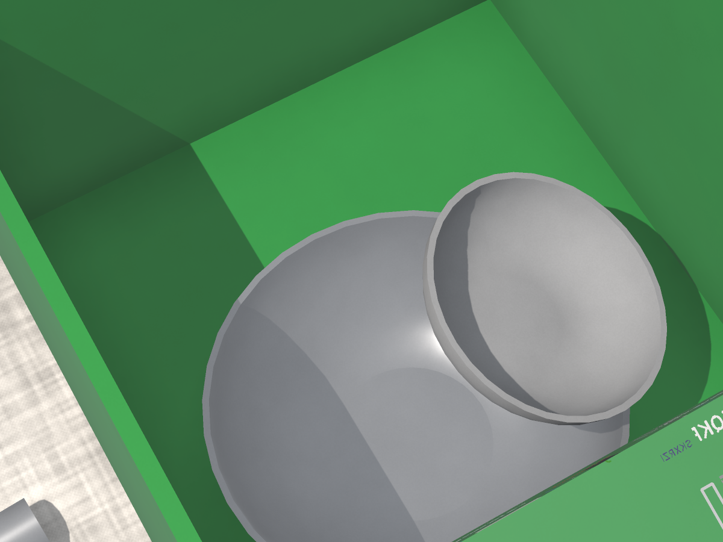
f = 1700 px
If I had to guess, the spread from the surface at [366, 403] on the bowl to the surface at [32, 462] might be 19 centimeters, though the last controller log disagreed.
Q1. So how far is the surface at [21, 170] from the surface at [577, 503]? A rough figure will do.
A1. About 32 centimeters

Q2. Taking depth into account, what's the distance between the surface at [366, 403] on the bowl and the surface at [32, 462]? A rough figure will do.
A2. About 16 centimeters

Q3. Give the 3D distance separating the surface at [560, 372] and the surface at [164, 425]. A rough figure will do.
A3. About 19 centimeters

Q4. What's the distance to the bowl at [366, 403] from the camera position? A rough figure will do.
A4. About 81 centimeters

